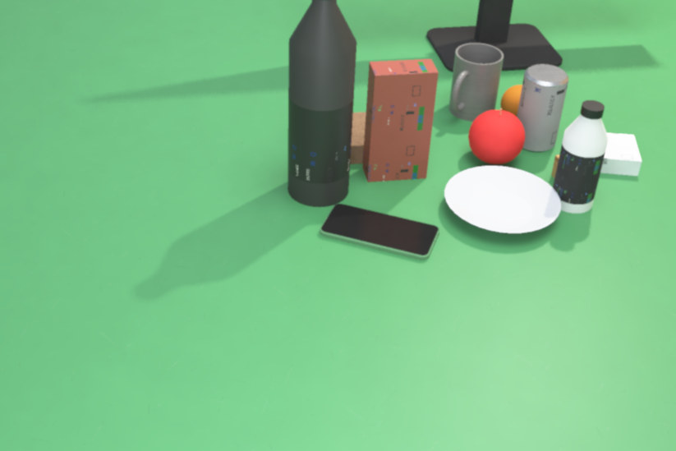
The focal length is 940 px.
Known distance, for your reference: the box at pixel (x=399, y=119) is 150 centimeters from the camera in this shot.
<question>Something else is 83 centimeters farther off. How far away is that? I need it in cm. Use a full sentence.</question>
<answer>Going by the figure you gave, it's 233 centimeters.</answer>
